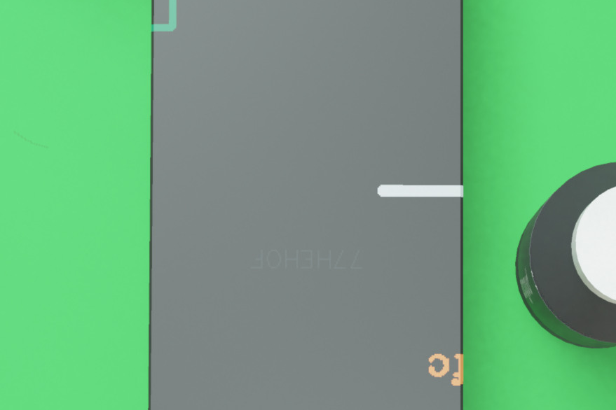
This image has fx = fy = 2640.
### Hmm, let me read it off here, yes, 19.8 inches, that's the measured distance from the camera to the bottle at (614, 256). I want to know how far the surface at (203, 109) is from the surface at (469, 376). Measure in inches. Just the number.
3.4

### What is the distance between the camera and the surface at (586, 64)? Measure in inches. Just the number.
23.1

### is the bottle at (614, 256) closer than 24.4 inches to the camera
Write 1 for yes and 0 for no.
1

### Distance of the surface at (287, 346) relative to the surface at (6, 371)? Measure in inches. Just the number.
2.7

